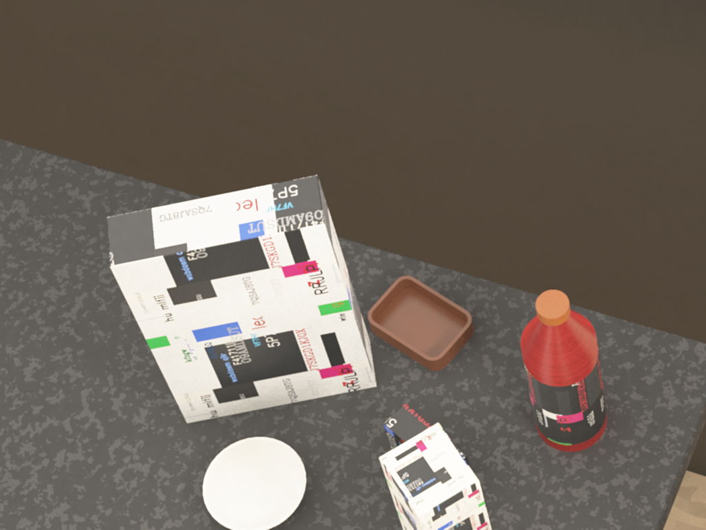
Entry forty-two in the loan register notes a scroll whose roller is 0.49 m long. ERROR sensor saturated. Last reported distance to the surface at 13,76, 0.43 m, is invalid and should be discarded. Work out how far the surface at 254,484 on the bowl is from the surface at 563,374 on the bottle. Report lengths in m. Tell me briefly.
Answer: Approximately 0.35 m.
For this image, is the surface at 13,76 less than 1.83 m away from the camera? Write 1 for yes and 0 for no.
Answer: 0
